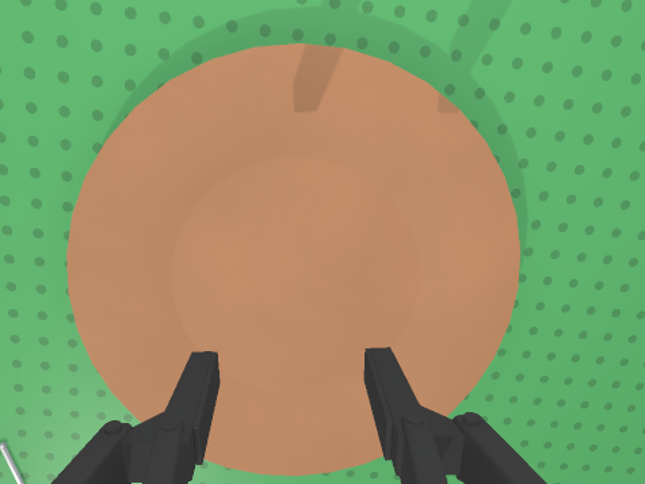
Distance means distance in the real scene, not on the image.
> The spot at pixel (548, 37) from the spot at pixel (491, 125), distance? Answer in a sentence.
The segment joining the spot at pixel (548, 37) and the spot at pixel (491, 125) has a length of 0.04 metres.
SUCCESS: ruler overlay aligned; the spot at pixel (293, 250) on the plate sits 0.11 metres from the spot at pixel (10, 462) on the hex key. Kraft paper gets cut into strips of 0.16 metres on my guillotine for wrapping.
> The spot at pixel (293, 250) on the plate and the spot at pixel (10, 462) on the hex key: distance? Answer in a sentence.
The vector from the spot at pixel (293, 250) on the plate to the spot at pixel (10, 462) on the hex key has a length of 0.11 metres.
